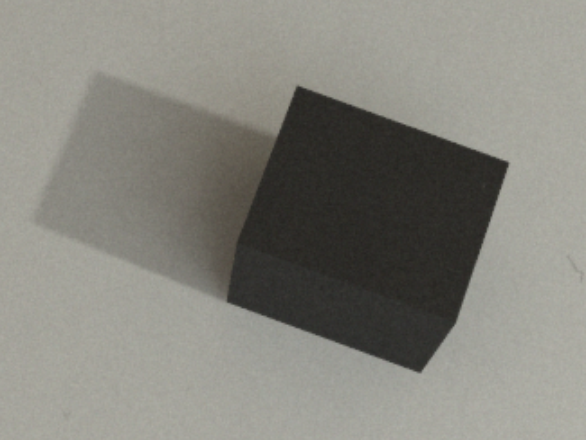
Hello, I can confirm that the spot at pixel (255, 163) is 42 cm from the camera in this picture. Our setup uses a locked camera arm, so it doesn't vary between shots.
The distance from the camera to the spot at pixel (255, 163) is 42 cm.
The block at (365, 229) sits 37 cm from the camera.
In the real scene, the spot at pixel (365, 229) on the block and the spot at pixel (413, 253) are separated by 1 cm, point to point.
